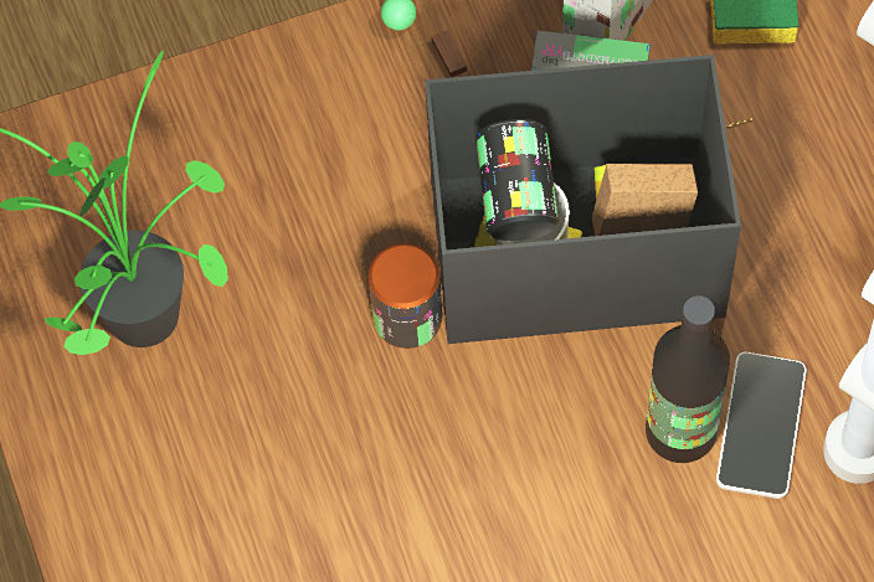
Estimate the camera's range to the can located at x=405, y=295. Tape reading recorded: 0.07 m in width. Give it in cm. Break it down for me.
Physical size = 7.0 cm (as stated)
Edge pixels: (370, 298), (440, 294)
Size in pixels = sqrt((440 - 370)**2 + (298 - 294)**2) = 70 px
Focal length ~ 2610 px
Distance = focal length * physical size / size in pixels = 2610 * 7.0 / 70 = 261.0 cm
